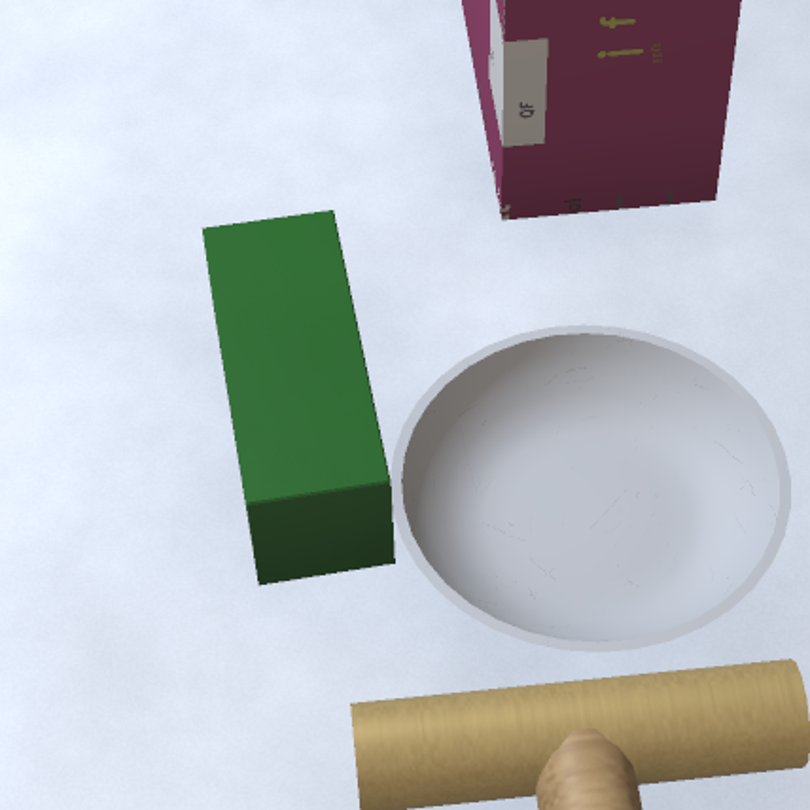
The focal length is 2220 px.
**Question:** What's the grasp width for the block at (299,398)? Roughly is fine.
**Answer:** 4cm

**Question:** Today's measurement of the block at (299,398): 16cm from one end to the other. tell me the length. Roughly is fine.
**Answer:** 16cm

